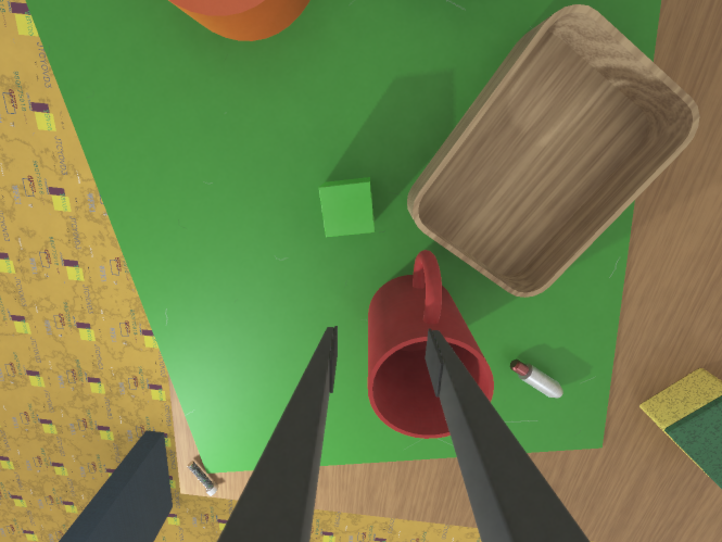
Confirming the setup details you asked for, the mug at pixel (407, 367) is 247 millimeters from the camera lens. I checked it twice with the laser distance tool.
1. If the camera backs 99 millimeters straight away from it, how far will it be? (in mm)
Going by the figure you gave, it's 346 millimeters.
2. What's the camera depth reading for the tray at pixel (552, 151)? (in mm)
It's 214 millimeters away.
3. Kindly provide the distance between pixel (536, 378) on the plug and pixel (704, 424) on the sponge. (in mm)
Straight line: 120 millimeters.
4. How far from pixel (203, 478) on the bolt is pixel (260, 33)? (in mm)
I get 372 millimeters.
